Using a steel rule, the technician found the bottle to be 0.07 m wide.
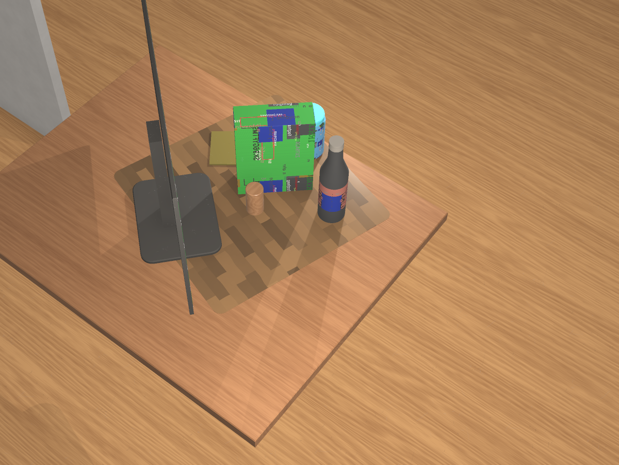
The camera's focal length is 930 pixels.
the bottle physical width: 0.07 m.
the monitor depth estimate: 2.44 m.
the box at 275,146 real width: 0.2 m.
